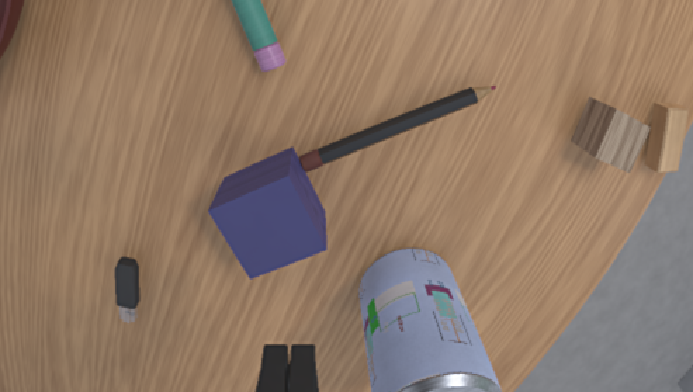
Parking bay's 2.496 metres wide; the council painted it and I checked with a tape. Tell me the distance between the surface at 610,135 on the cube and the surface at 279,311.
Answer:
Around 0.25 metres.
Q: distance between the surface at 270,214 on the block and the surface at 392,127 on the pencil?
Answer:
That's roughly 0.085 metres.
